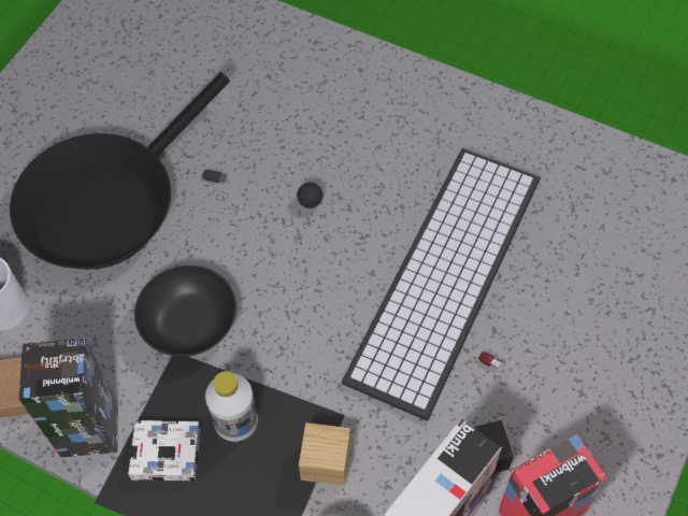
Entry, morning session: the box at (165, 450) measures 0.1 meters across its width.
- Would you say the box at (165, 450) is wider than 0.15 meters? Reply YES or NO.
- NO.
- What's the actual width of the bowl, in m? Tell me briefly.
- 0.16 meters wide.
